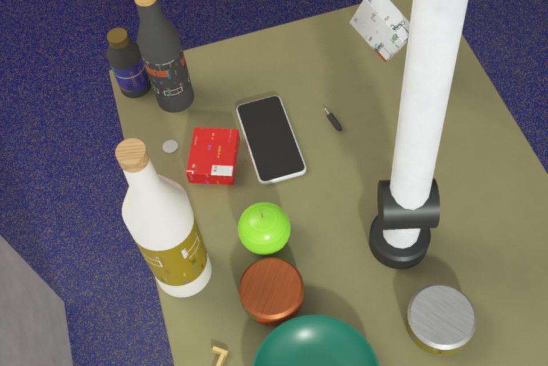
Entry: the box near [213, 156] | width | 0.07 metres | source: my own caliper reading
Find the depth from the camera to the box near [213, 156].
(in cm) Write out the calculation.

Actual size = 7.0 cm (your figure)
Opposite edges: (189, 153), (237, 159)
Apparent size = sqrt((237 - 189)^2 + (159 - 153)^2) = 48 px
Focal length ≈ 660 px
Depth = focal length * actual size / apparent size = 660 * 7.0 / 48 = 96.2 cm
